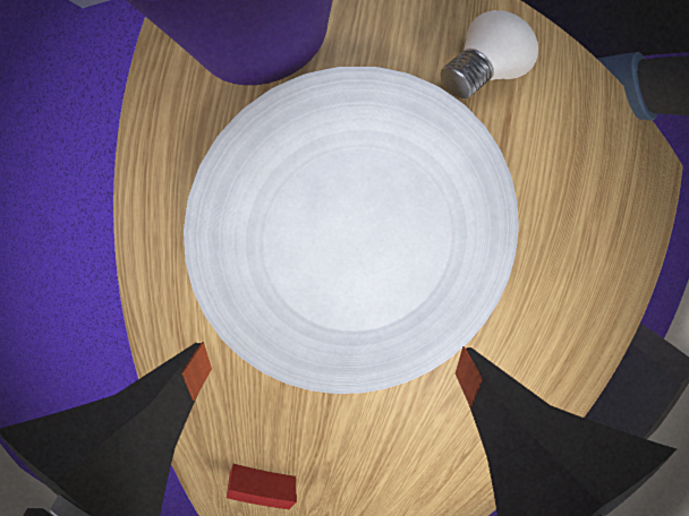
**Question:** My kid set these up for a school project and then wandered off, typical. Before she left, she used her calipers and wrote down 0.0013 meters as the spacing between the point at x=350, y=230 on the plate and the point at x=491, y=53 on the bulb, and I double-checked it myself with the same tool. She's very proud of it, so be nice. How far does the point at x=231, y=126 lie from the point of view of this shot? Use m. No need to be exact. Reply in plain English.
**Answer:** The camera is 0.14 meters from the point at x=231, y=126.

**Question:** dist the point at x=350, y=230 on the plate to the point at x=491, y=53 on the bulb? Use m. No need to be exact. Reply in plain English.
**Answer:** I think there's been a mix-up: it looks like 0.15 meters, not 0.0013 meters.

